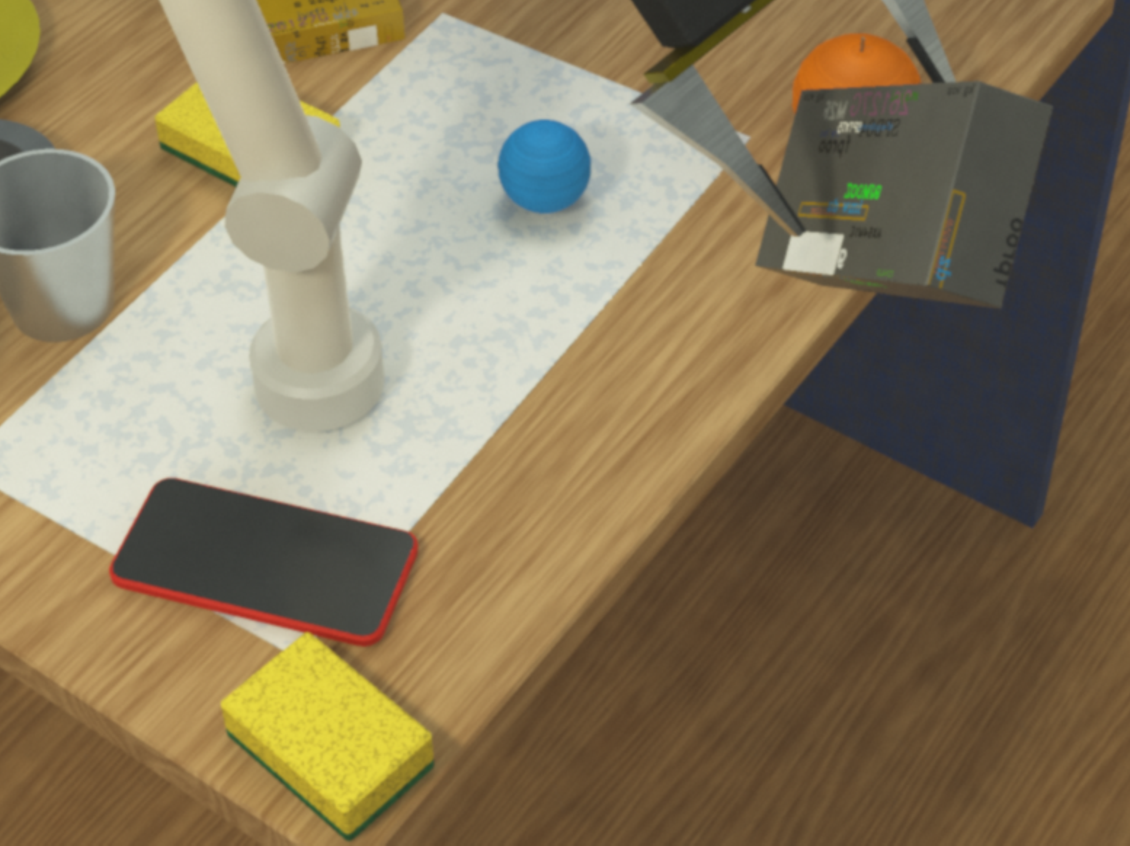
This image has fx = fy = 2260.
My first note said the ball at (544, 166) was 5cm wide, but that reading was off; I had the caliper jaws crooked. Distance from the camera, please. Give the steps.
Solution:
Real size ≈ 5.4 cm
Opposite edges: (511, 199), (576, 134)
Apparent size = √((576 − 511)² + (199 − 134)²) = 92 px
Depth = focal length × real size ÷ apparent size = 2260 × 5.4 ÷ 92 = 132.7 cm
